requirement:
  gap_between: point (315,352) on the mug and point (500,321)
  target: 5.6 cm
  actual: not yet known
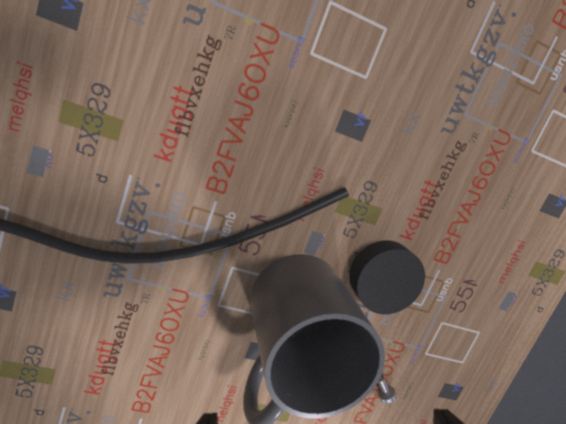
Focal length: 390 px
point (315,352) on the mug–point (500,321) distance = 16.9 cm
